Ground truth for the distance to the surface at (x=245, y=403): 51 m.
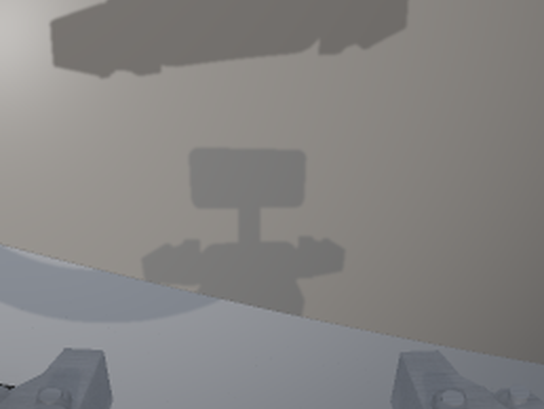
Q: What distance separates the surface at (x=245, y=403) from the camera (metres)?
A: 51 m can't be right. It looks like about 1.976 m.
